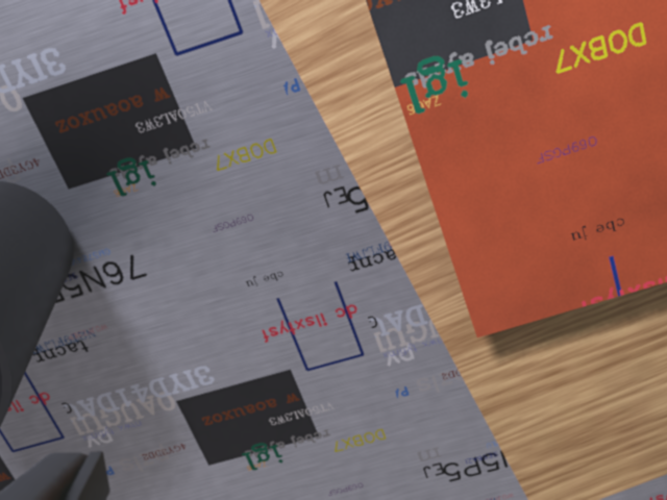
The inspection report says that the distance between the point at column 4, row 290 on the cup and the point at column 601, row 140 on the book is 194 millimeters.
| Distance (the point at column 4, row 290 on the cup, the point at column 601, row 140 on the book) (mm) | 194 |
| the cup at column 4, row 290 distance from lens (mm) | 240 |
